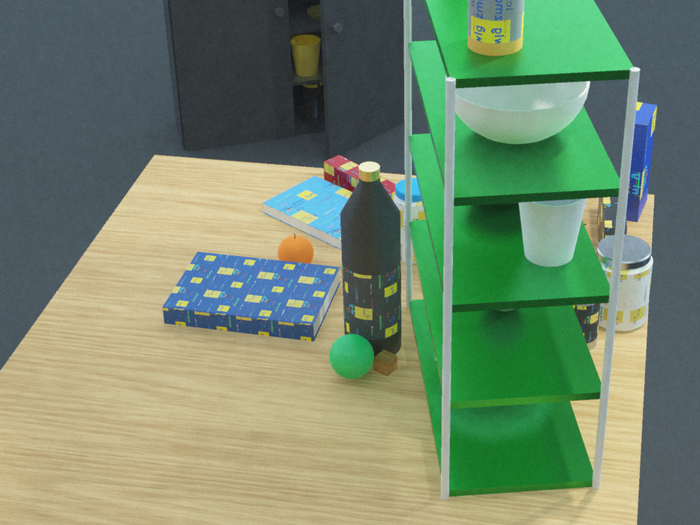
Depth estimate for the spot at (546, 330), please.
1.83 m

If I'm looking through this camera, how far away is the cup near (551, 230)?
1.65 m

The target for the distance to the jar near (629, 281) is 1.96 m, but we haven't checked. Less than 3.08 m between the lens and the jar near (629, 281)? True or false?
true

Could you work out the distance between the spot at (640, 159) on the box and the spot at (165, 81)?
2.43 m

